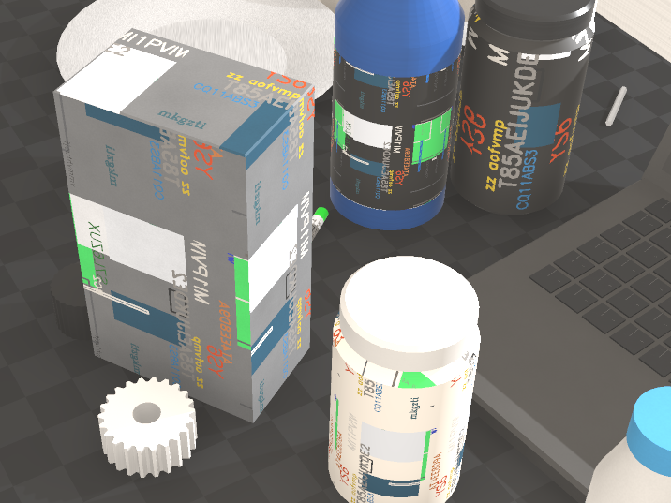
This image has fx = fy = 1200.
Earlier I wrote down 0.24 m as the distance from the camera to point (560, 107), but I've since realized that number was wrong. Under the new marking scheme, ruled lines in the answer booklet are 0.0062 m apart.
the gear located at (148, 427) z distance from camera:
0.551 m.
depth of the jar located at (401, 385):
0.475 m.
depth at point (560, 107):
0.652 m.
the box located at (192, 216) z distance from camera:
0.508 m.
